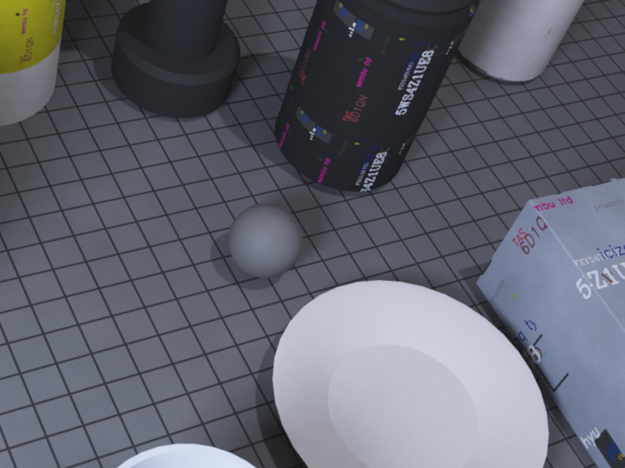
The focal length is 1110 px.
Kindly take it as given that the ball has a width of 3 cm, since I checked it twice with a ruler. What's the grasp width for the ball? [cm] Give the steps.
Physical size ≈ 3.0 cm (from the question)
Answer: 3.0 cm
